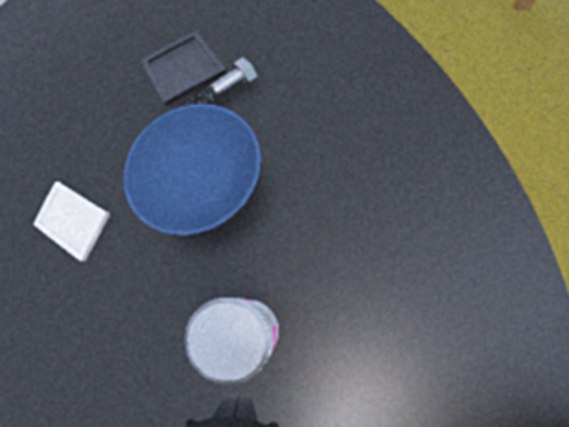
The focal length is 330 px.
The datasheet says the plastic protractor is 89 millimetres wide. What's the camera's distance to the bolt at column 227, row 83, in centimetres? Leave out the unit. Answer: 40.3
